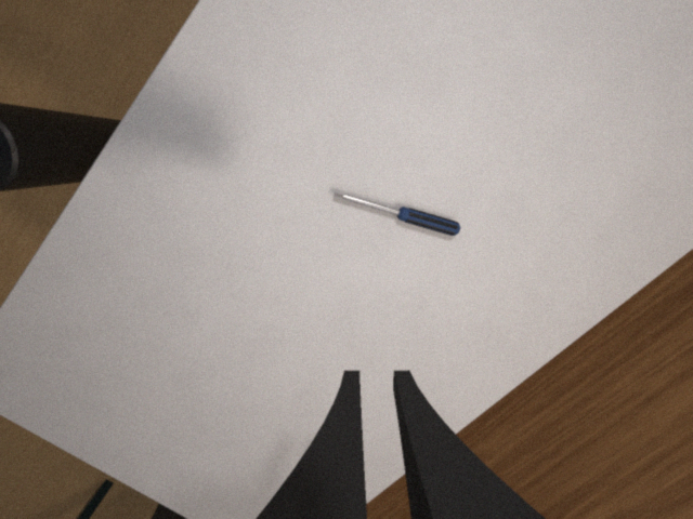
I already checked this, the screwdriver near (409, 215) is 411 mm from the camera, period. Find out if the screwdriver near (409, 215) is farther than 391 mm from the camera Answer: yes
